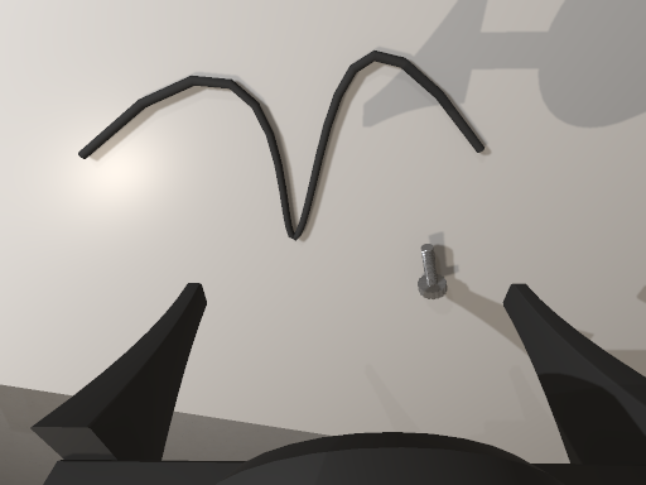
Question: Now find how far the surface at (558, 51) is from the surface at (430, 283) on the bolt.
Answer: 0.14 metres

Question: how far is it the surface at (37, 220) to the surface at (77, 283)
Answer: 0.054 metres

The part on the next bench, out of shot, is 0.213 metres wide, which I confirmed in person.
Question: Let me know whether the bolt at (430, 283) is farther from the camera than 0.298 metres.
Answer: no

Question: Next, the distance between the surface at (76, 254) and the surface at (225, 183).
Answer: 0.123 metres

